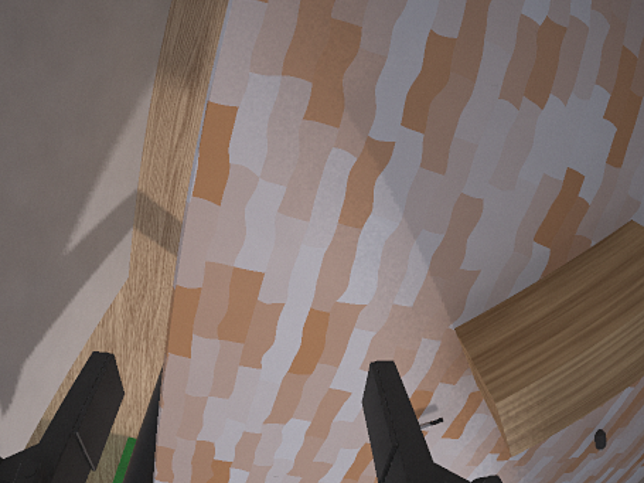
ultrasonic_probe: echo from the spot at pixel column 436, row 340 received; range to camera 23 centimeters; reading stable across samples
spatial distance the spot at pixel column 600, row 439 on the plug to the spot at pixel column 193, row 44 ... 105.5 centimeters
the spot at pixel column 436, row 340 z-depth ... 23 centimeters
